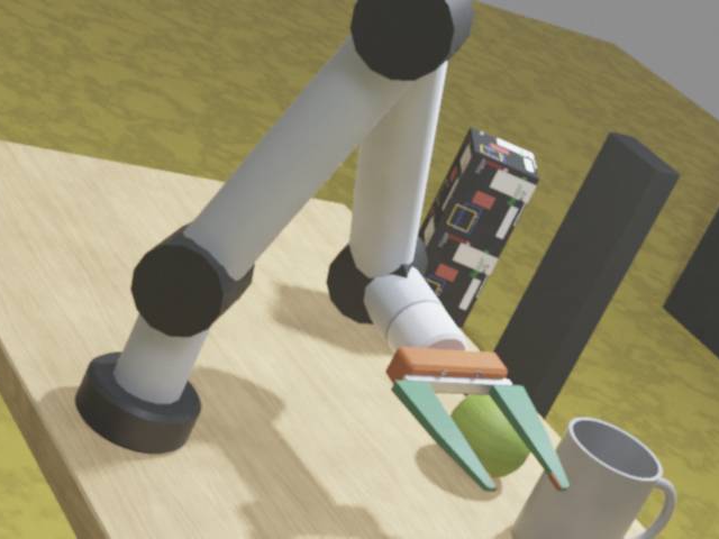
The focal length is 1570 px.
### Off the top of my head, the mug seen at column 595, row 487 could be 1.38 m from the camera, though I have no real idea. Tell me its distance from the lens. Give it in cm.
122.9

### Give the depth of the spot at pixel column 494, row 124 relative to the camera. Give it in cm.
517.4

